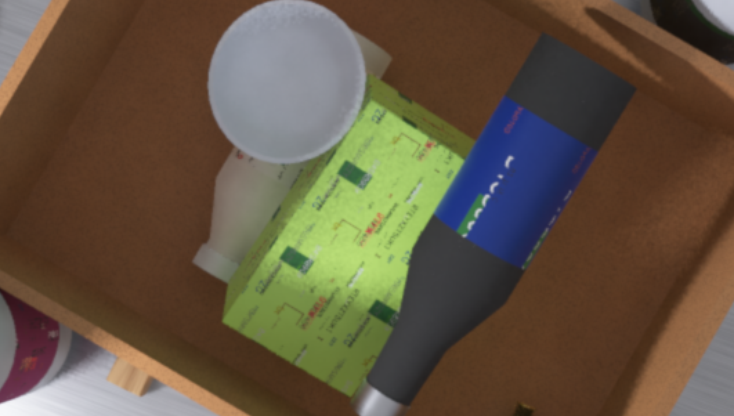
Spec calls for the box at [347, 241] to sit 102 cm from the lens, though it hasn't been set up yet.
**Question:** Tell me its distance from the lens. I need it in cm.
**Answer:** The scene depth at the box at [347, 241] is 94.3 cm.

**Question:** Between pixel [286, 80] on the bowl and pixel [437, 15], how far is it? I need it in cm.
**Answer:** The distance from pixel [286, 80] on the bowl to pixel [437, 15] is 14.3 cm.

